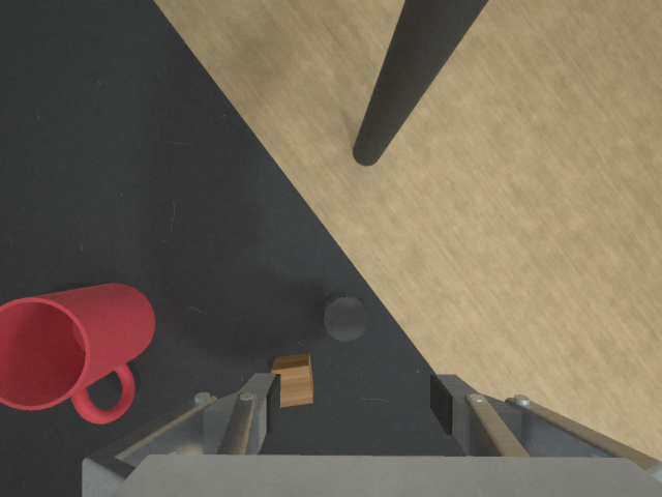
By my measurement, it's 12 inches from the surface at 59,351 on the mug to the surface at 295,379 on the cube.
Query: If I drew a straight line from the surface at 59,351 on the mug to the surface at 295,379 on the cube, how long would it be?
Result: 12 inches
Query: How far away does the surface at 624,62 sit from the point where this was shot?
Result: 56 inches
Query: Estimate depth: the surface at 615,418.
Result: 56.2 inches
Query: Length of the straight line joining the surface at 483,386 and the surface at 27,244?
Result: 62.9 inches
